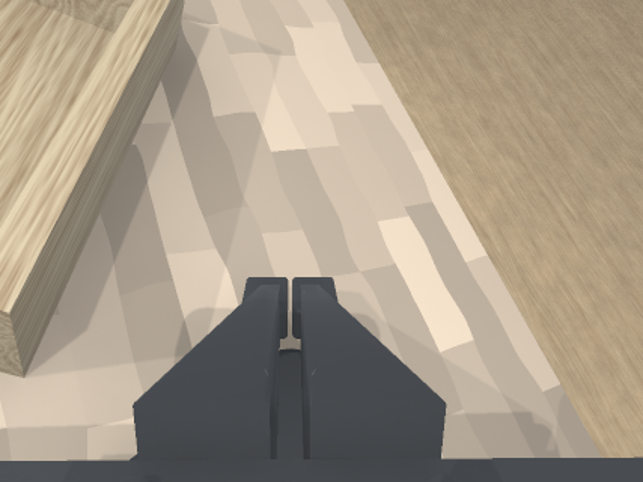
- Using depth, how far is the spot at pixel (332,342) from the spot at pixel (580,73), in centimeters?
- 224.2 centimetres
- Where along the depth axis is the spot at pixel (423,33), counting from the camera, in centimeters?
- 175.5 centimetres
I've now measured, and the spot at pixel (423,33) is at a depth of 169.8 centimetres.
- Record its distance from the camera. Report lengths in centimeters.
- 169.8 centimetres
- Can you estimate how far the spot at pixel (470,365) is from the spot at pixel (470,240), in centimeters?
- 4.4 centimetres
